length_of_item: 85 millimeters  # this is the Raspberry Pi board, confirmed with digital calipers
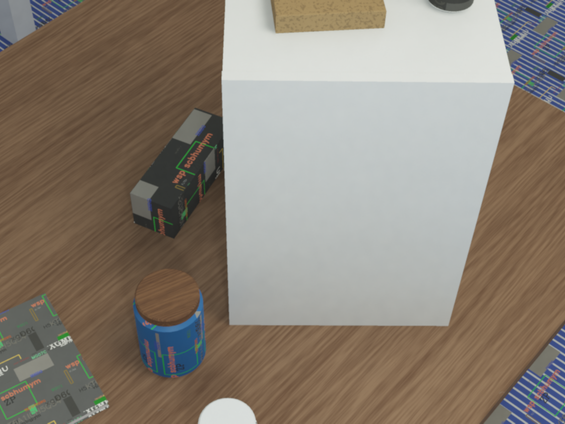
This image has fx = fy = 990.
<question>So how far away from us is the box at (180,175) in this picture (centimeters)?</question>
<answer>It's about 145.3 centimeters away.</answer>
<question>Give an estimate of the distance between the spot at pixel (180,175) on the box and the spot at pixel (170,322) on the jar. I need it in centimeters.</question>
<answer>It comes to 30.5 centimeters.</answer>
